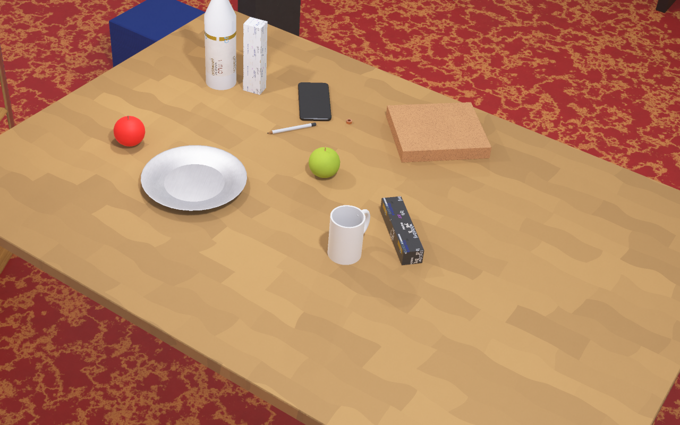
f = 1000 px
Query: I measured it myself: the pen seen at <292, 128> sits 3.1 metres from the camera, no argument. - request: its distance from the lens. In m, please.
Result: 3.1 metres
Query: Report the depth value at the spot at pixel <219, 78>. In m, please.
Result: 3.22 metres
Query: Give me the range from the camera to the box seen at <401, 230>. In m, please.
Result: 2.7 metres
